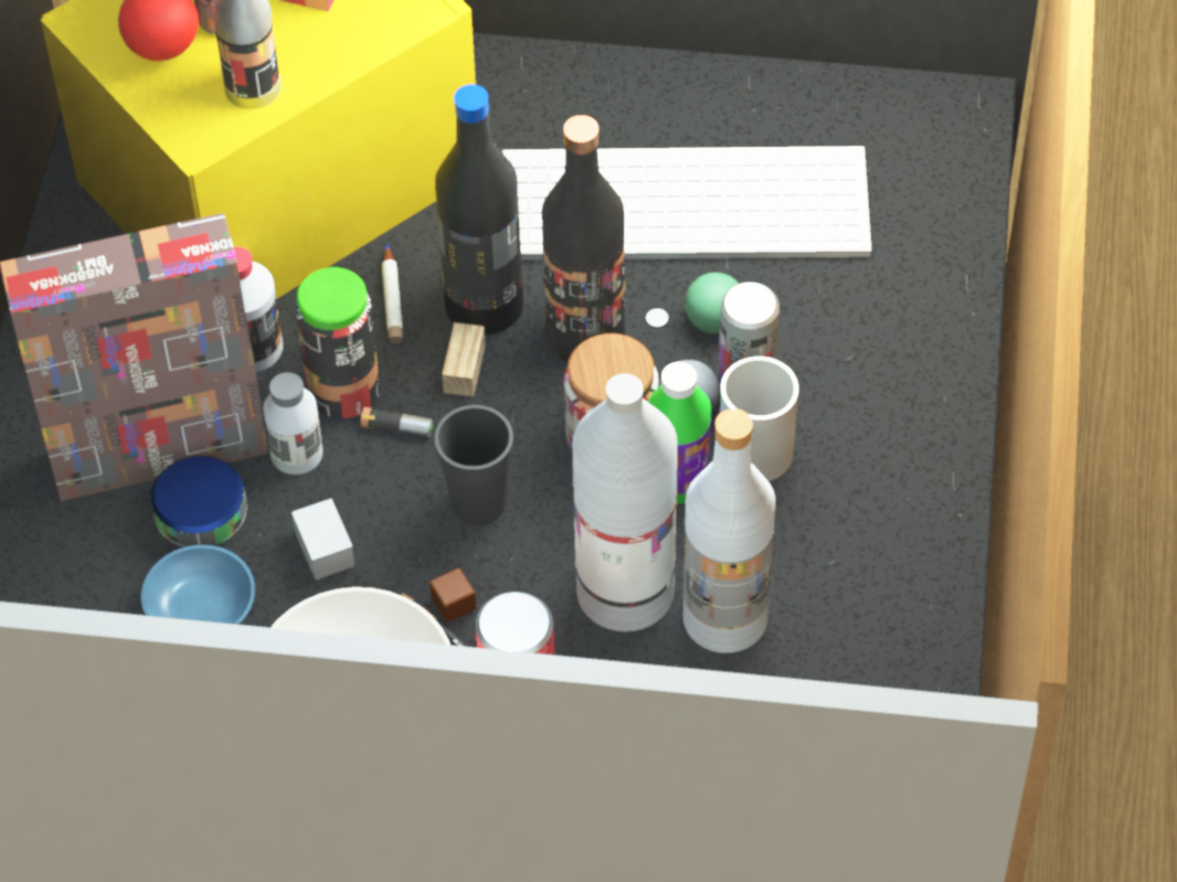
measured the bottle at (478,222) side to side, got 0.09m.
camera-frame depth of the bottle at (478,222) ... 3.54m
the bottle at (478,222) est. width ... 0.09m
